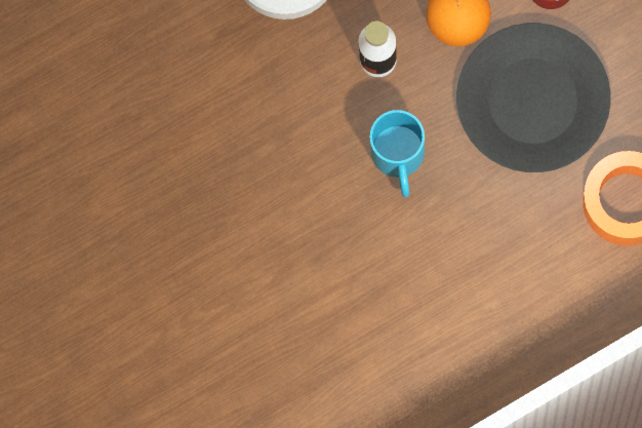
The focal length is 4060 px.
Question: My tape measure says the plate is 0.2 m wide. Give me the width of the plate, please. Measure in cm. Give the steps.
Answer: Actual size ≈ 20.0 cm, as given
No estimate is needed, so the answer is 20.0 cm.
